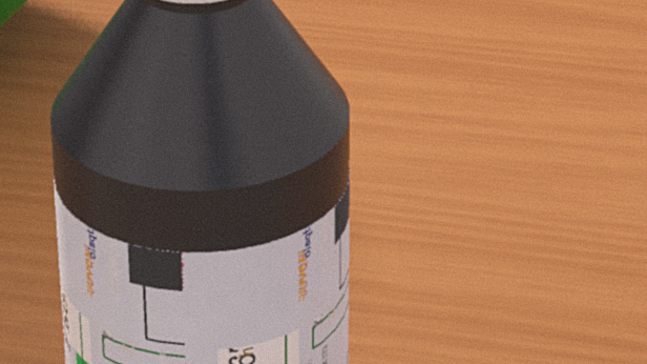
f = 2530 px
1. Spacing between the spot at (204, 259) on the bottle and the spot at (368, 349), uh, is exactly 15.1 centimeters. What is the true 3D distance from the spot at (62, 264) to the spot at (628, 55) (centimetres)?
Approximately 31.9cm
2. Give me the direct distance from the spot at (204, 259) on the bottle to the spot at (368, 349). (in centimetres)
15.1cm
